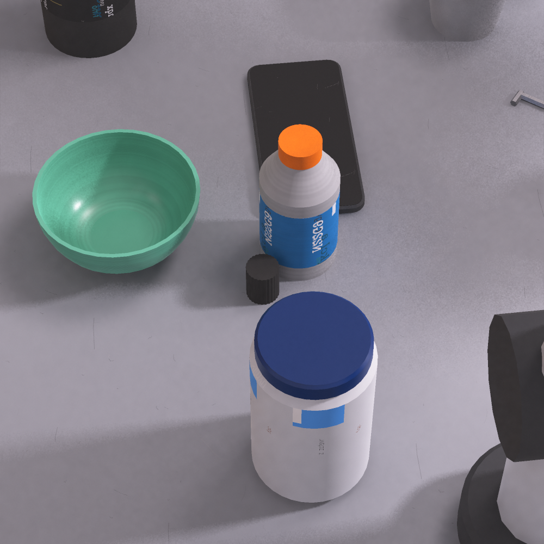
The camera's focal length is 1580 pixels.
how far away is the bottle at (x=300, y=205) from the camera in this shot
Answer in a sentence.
Relative to the camera, the bottle at (x=300, y=205) sits at a depth of 108.1 centimeters.
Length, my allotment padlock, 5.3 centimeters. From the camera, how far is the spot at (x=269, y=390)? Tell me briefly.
The spot at (x=269, y=390) sits 94.8 centimeters from the camera.
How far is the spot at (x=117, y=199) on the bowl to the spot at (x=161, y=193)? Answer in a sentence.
As the crow flies, the spot at (x=117, y=199) on the bowl to the spot at (x=161, y=193) is 3.5 centimeters.
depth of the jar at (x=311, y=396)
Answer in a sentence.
Measured from the camera, the jar at (x=311, y=396) is 93.5 centimeters away.
